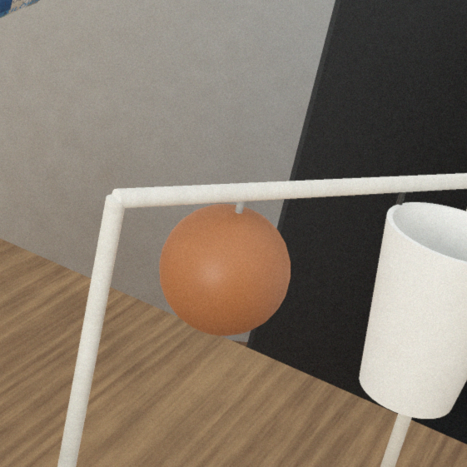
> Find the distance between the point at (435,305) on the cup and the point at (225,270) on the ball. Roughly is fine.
12 centimeters.
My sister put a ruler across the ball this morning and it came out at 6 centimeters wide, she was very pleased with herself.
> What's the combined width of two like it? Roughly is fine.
12 centimeters.
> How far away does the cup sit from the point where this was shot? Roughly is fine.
46 centimeters.
